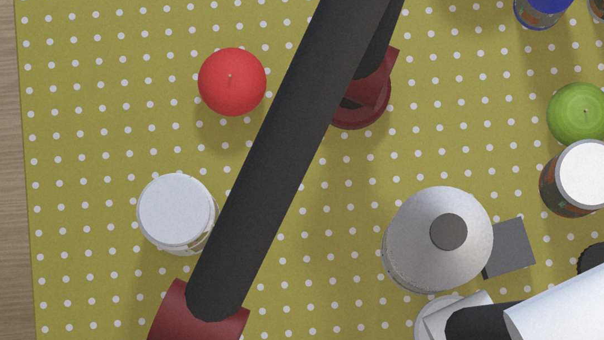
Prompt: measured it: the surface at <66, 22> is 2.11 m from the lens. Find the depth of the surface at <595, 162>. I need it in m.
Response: 1.93

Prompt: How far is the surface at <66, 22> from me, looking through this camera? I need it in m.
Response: 2.11

